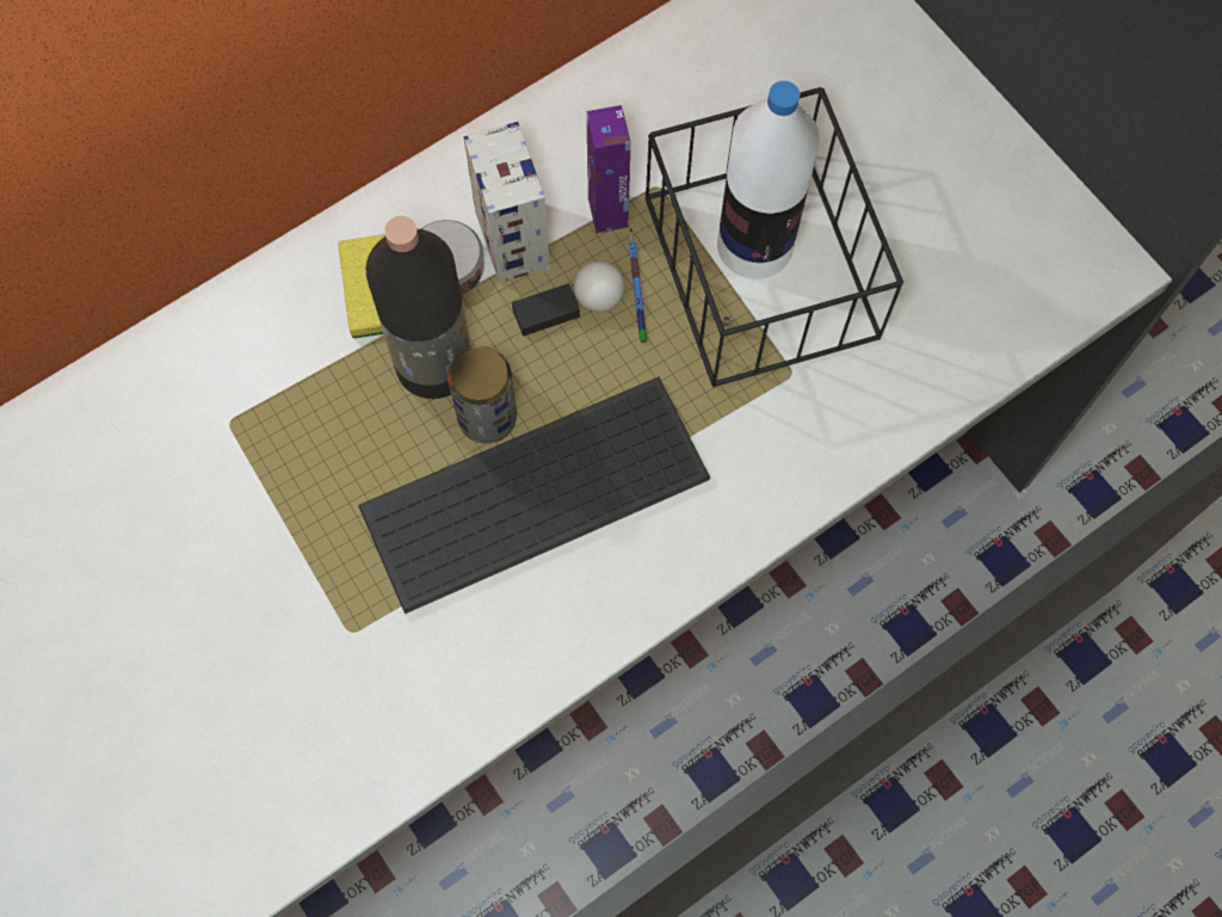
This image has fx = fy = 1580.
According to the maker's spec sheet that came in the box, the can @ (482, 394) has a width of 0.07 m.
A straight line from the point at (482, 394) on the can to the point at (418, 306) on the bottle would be 0.15 m long.
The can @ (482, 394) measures 0.07 m across.
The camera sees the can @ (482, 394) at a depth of 1.81 m.
